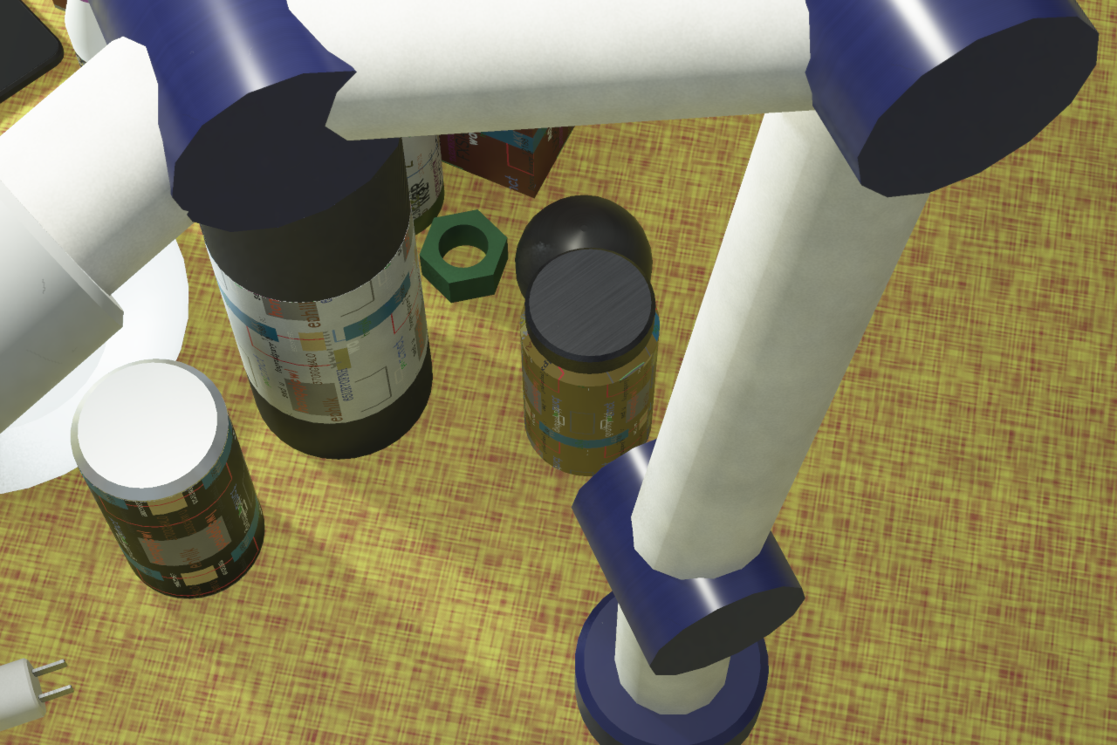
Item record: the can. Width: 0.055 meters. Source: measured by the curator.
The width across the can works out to 0.055 meters.
